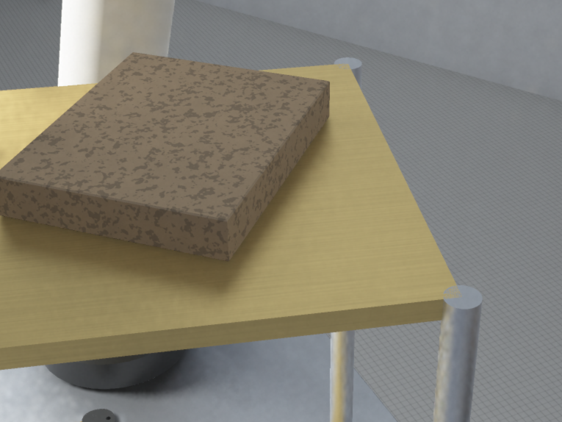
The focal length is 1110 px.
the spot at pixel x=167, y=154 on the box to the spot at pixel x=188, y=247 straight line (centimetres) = 6.1
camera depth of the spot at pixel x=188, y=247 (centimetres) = 54.4
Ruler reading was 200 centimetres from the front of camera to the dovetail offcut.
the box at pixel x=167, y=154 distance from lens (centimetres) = 58.1
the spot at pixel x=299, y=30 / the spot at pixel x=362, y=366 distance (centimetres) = 176.7
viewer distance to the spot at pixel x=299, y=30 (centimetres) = 382.6
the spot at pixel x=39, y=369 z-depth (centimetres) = 97.9
